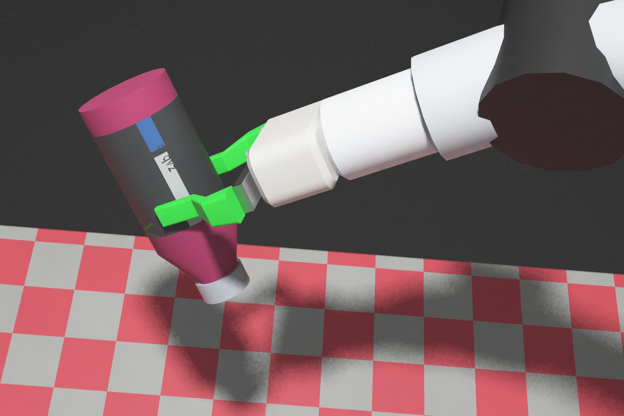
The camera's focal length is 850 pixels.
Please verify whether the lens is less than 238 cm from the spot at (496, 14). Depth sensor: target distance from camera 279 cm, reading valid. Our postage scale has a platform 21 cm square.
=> Nope.
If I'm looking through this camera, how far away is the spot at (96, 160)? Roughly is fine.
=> 243 cm.
